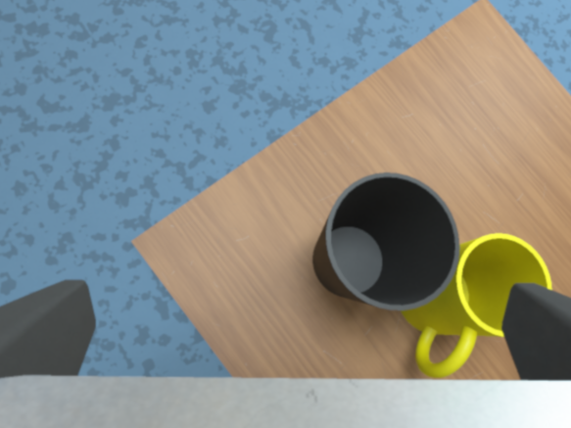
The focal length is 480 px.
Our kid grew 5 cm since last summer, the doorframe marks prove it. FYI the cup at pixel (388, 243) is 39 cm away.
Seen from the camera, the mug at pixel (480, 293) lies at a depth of 39 cm.
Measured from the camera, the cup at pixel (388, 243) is 39 cm away.
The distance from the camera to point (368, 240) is 41 cm.
